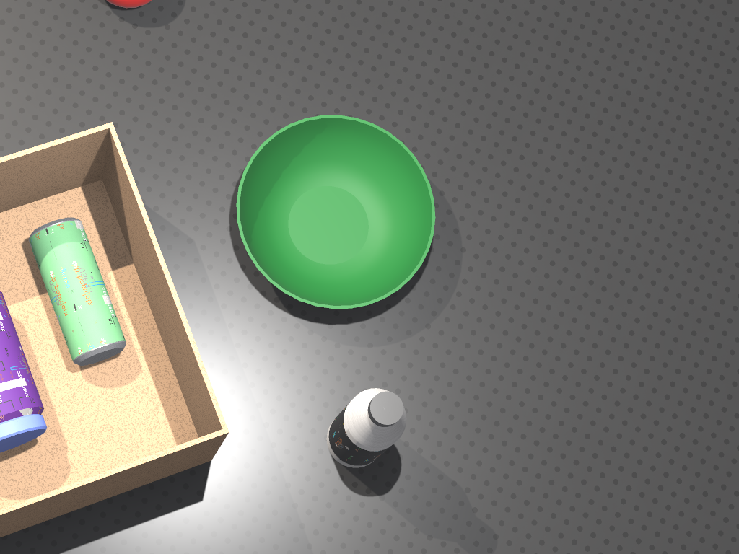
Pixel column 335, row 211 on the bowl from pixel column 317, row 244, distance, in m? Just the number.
0.04
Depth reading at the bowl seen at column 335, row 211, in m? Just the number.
2.01
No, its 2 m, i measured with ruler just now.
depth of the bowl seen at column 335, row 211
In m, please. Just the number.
2
